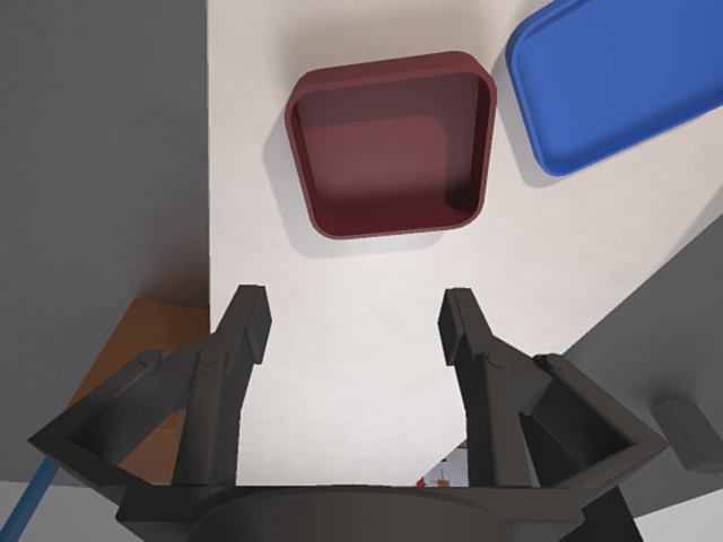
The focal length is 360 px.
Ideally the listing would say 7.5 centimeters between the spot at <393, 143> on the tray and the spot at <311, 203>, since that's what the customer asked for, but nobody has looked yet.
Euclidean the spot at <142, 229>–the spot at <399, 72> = 148 centimeters.
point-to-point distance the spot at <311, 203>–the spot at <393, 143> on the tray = 10 centimeters.
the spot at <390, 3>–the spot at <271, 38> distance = 9.9 centimeters.
